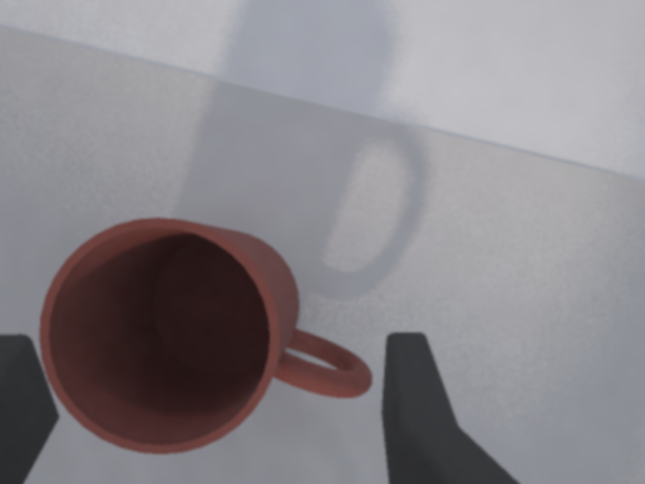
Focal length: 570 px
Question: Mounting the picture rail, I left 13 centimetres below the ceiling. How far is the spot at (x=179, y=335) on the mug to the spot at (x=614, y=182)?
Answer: About 22.9 centimetres.

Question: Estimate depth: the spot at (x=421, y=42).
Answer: About 28.8 centimetres.

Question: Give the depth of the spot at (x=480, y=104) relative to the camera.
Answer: About 28.7 centimetres.

